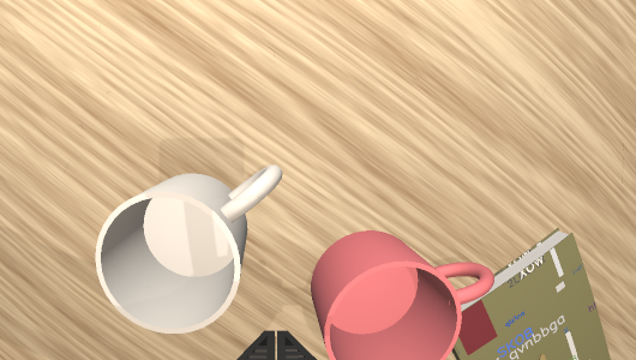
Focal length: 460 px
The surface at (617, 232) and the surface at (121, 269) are 40 centimetres apart.
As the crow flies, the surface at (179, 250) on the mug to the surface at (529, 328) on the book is 27 centimetres.
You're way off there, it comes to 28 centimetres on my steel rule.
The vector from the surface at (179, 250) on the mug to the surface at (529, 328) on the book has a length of 28 centimetres.
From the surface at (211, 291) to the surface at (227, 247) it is 5 centimetres.
